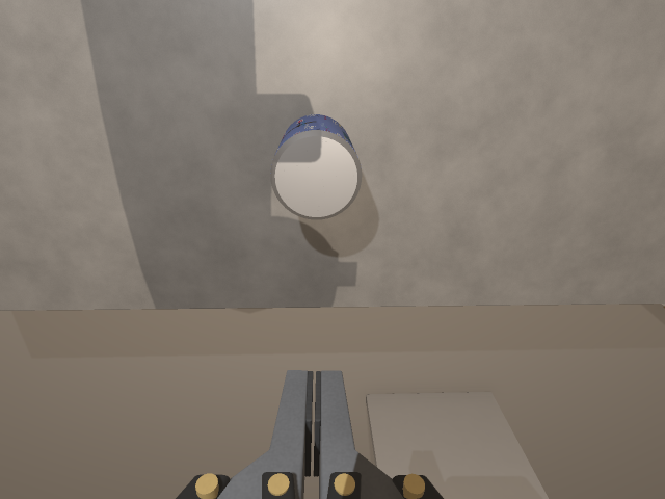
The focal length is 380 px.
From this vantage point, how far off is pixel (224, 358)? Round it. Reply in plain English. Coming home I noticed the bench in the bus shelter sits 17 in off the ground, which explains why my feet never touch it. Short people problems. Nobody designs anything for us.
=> I'd estimate 60 in.
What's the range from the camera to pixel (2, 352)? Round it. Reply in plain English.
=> It's 58 in away.
